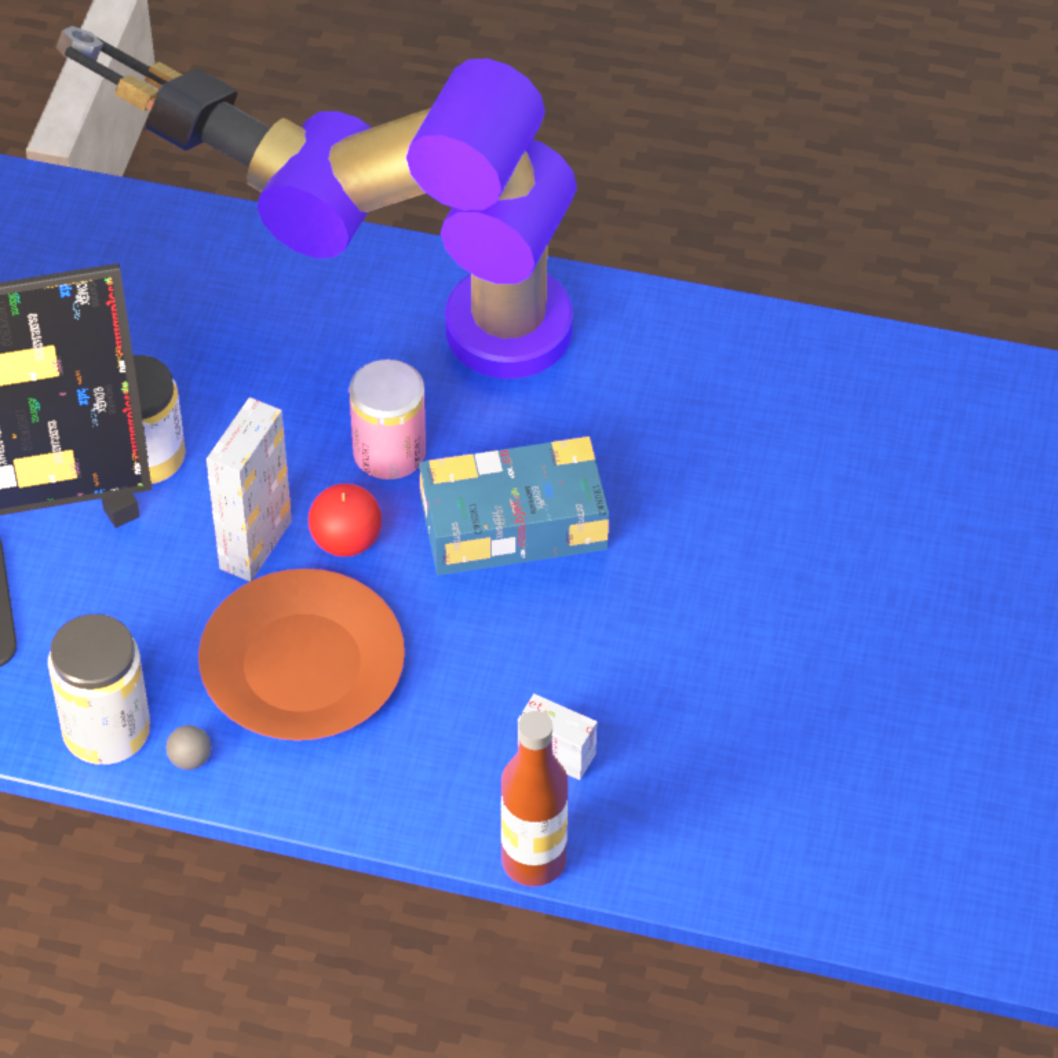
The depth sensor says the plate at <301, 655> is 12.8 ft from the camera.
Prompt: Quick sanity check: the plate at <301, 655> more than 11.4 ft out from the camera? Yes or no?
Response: yes

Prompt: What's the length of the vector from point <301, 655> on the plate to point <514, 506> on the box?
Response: 1 ft

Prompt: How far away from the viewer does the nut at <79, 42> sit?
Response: 13.4 ft

